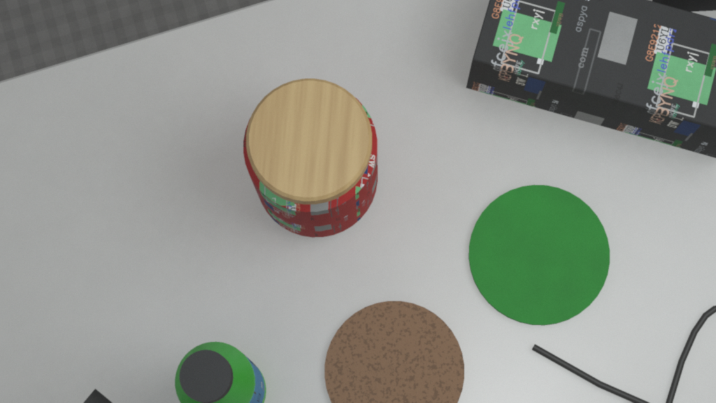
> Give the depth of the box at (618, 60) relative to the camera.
0.947m, roughly.
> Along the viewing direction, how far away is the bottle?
0.824m, roughly.
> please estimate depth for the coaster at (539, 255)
Roughly 0.986m.
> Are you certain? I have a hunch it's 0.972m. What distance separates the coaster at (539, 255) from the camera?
0.986m.
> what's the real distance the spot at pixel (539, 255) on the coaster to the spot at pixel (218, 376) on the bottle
Roughly 0.267m.
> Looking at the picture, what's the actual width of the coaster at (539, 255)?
Close to 0.098m.
